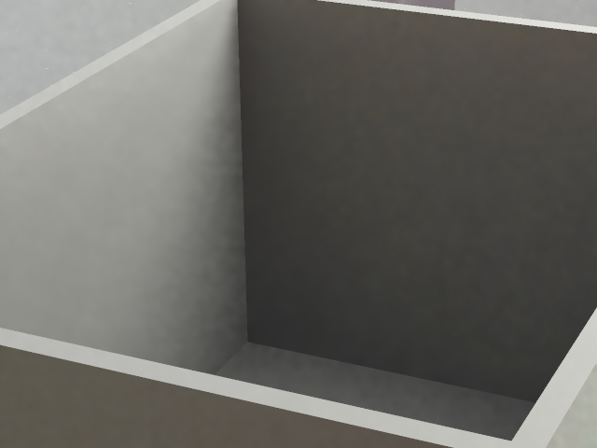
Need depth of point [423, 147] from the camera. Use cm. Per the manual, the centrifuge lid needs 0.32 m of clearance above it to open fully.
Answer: 88.4
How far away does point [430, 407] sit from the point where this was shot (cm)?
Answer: 91.3
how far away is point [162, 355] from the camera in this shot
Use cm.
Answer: 88.5
